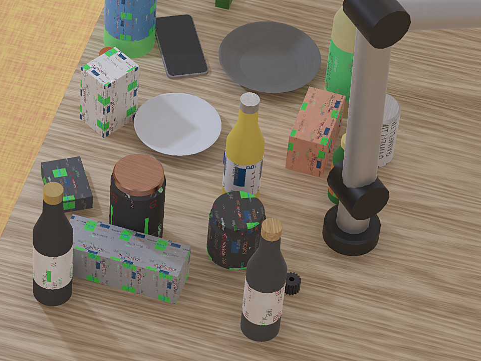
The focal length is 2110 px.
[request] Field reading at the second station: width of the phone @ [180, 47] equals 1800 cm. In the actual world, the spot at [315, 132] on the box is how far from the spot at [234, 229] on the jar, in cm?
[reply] Around 27 cm.
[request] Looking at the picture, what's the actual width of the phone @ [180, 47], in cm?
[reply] About 7 cm, going by the photo. Is 1800 cm a typo?
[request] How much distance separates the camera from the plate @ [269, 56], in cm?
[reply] Around 362 cm.
